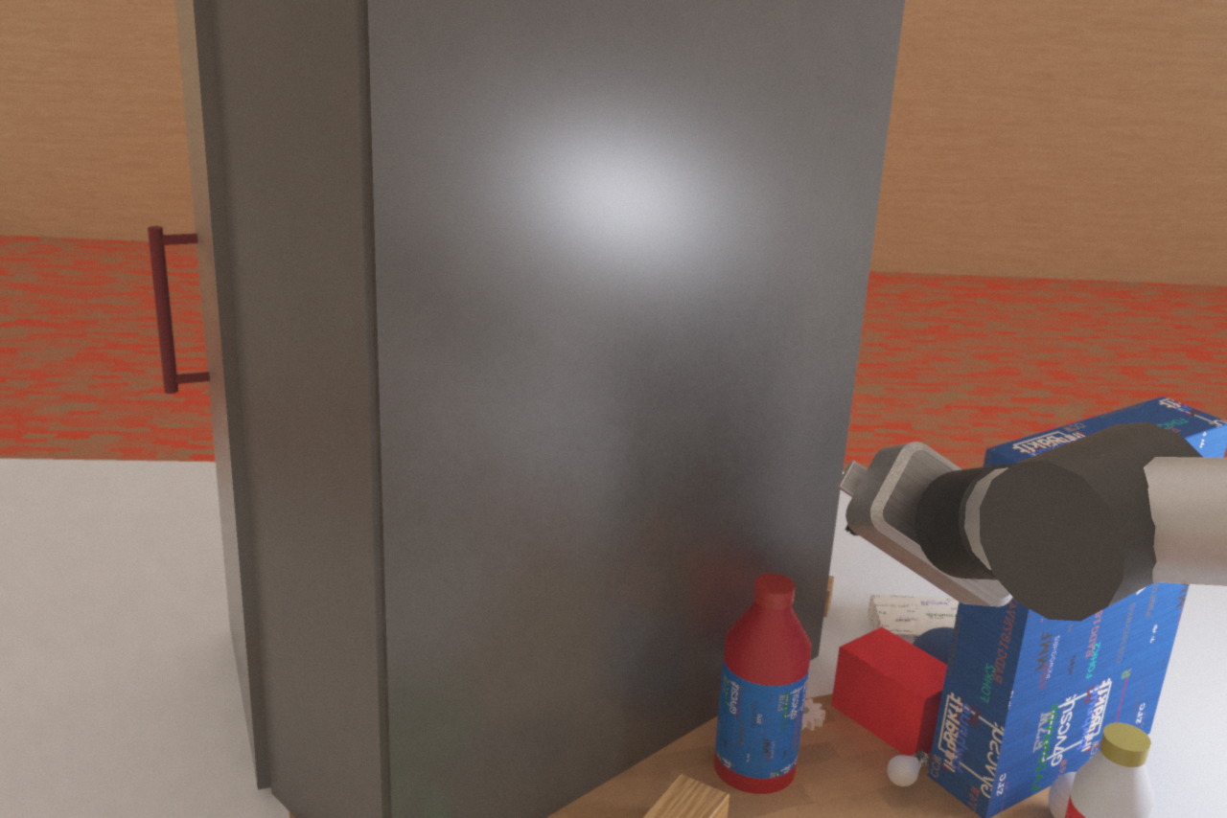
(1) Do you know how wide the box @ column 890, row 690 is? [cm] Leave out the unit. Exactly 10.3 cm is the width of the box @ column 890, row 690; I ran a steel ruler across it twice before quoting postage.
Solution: 10.3
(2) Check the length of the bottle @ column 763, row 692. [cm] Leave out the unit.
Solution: 19.4
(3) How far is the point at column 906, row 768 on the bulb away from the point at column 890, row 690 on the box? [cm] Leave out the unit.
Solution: 7.4
